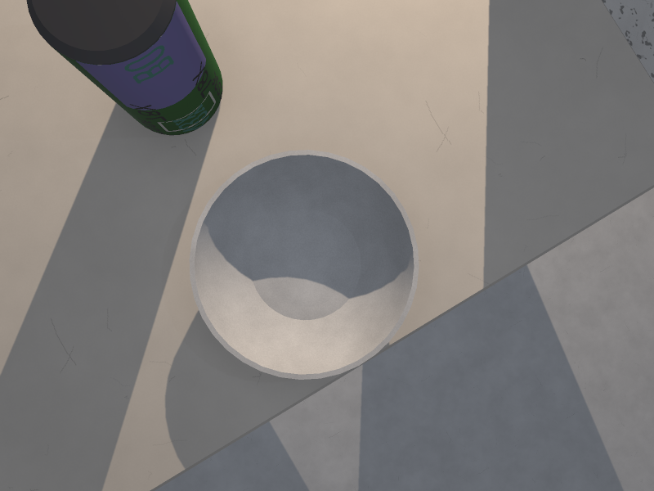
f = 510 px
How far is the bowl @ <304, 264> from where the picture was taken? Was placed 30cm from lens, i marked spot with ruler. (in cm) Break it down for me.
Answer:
Distance = 30.0 cm (as stated)
There's nothing to calculate: the depth is 30.0 cm.
